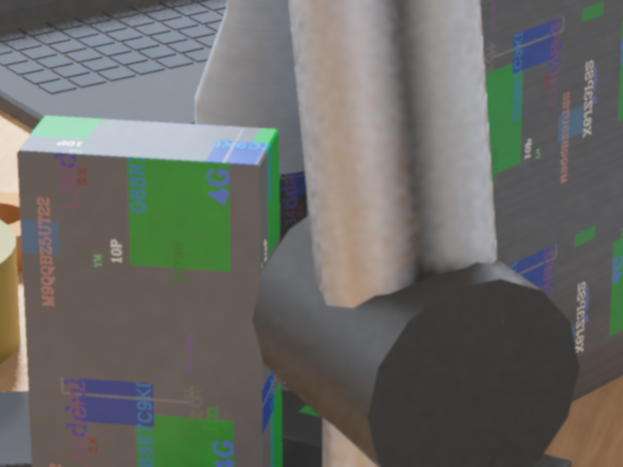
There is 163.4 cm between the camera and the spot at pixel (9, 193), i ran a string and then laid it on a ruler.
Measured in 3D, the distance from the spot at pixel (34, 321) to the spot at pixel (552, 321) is 33.1 cm.
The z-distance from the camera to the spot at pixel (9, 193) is 163.4 cm.
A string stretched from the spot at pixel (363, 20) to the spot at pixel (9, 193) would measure 75.5 cm.
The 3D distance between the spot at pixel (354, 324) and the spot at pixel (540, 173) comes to 41.4 cm.
